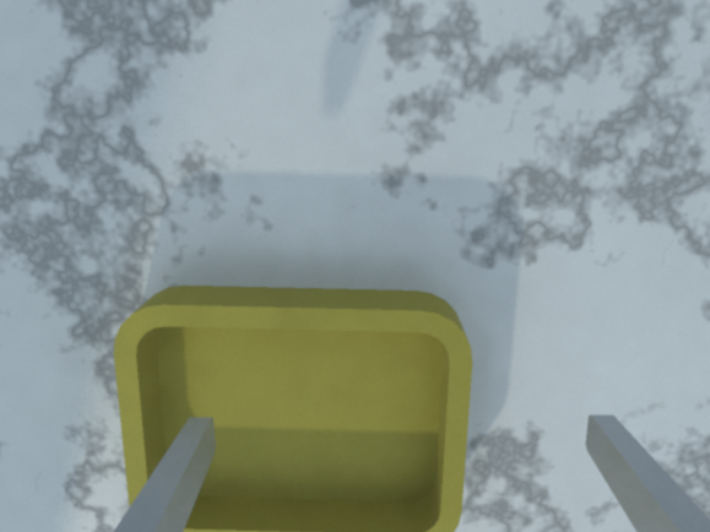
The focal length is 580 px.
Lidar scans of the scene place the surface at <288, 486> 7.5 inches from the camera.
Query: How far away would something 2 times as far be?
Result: 15 inches
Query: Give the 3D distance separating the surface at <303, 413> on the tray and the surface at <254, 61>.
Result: roughly 4.1 inches
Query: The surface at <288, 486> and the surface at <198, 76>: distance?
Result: roughly 5.1 inches
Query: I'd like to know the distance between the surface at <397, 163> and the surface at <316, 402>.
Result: roughly 3 inches
